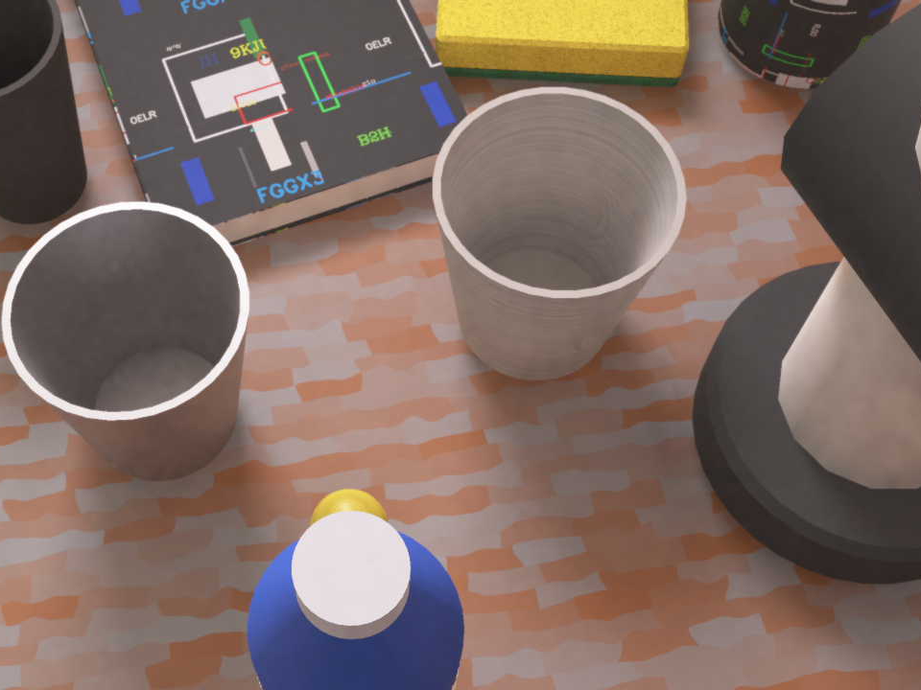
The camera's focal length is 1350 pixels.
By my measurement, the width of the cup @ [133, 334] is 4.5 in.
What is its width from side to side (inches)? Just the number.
4.5

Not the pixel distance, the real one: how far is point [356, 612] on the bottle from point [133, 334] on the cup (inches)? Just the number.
11.3

